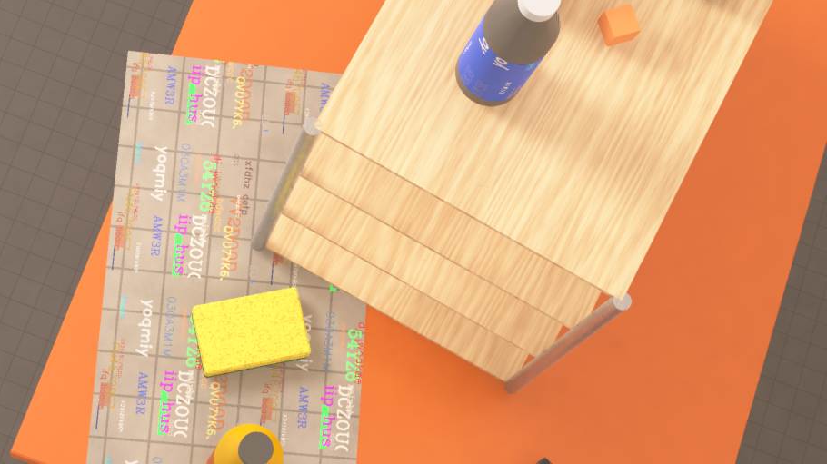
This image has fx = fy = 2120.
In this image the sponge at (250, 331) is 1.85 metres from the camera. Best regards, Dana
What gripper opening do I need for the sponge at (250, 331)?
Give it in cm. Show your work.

Depth = 185.0 cm (given)
Endpoints: (244, 297), (258, 367)
Apparent span = sqrt((258 - 244)^2 + (367 - 297)^2) = 71 px
True span = depth * apparent span / focal length = 185.0 * 71 / 2120 = 6.2 cm
